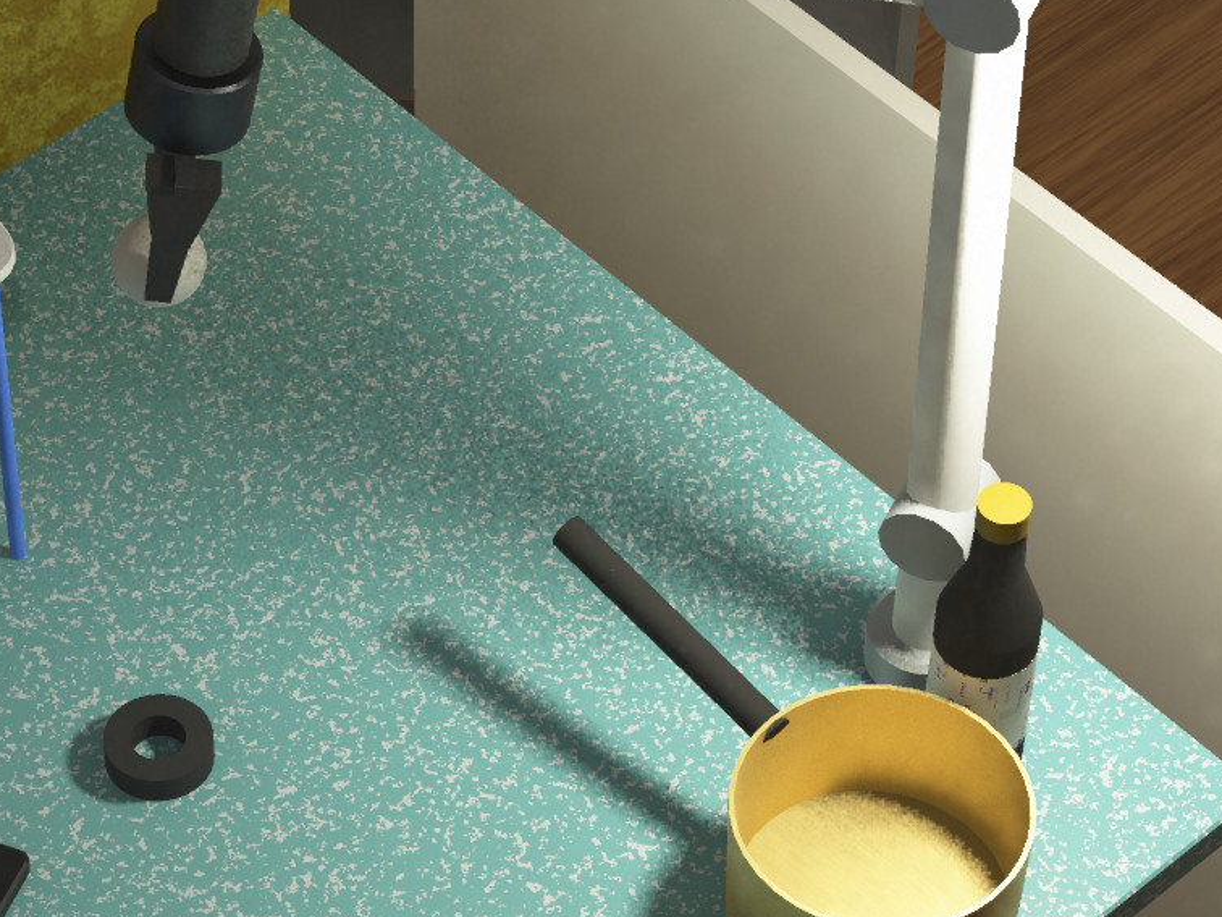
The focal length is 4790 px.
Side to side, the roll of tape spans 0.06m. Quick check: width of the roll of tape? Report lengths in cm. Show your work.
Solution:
Actual span = 6.0 cm (your figure)
So the width is 6.0 cm.
